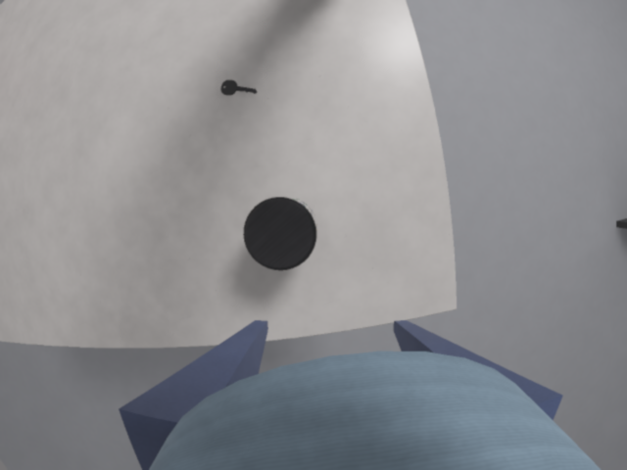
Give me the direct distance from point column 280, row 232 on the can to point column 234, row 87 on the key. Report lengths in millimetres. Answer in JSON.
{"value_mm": 230}
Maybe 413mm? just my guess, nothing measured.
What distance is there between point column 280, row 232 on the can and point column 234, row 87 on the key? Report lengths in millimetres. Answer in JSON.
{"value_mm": 230}
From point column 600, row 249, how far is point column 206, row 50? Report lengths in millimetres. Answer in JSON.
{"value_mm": 2161}
